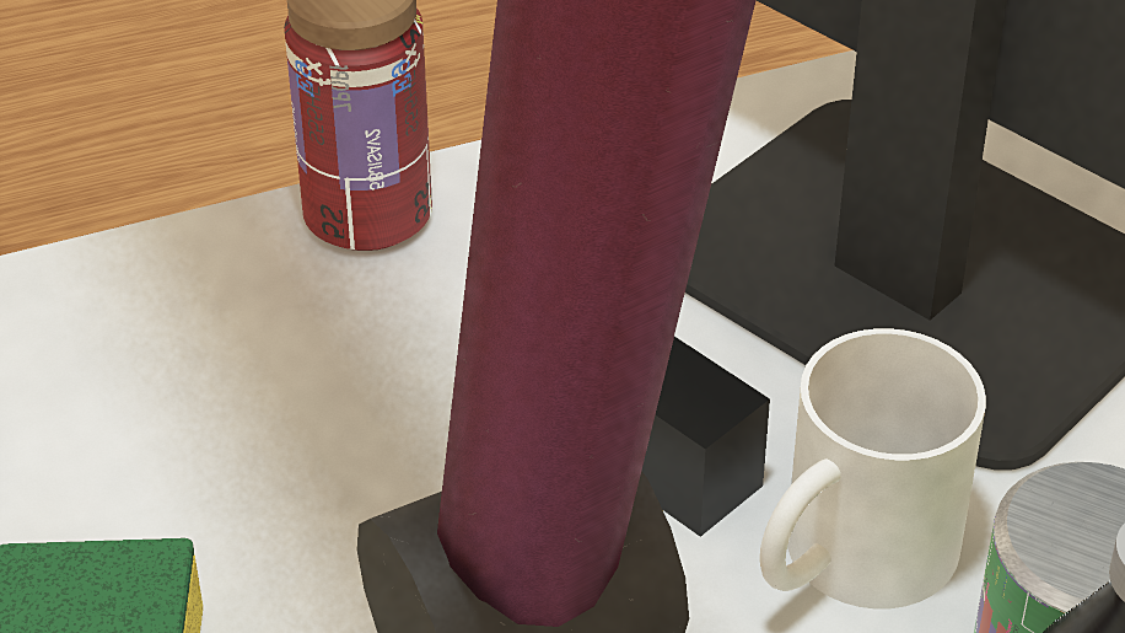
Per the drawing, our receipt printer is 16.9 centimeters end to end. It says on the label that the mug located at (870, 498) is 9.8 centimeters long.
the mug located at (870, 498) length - 9.8 centimeters
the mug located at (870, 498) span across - 6.2 centimeters
